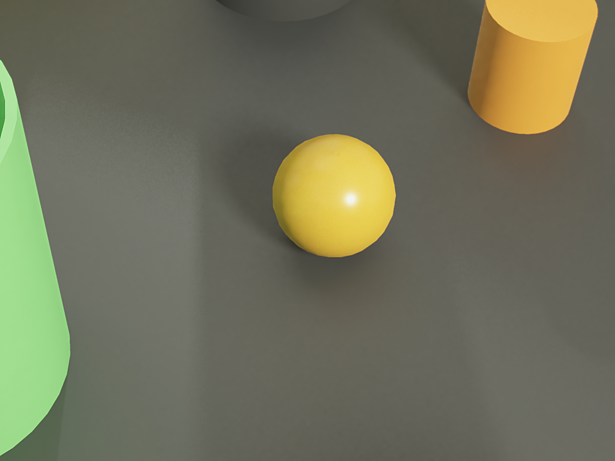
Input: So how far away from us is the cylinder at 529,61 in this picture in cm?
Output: About 42.6 cm.
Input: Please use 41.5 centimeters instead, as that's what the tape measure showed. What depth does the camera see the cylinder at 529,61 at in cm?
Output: 41.5 cm.
